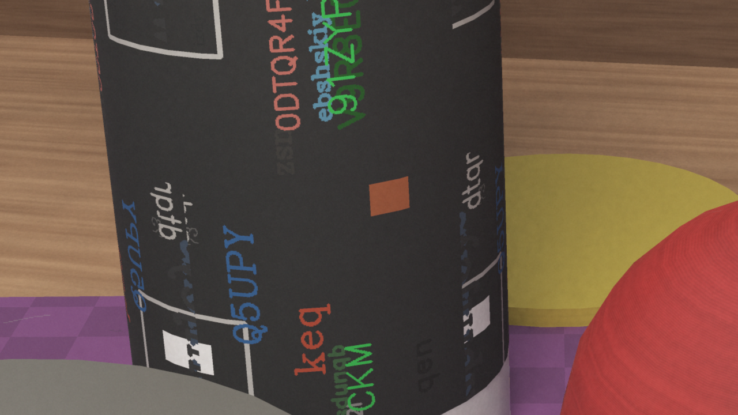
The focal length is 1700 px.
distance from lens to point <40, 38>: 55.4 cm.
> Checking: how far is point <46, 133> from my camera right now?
Approx. 46.7 cm.
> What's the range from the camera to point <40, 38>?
55.4 cm.
